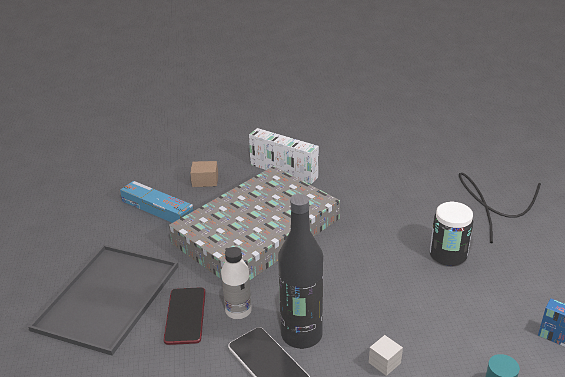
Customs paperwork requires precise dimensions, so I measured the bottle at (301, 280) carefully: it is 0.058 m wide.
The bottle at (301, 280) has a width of 0.058 m.
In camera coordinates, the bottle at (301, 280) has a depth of 0.849 m.
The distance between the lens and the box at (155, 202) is 1.177 m.
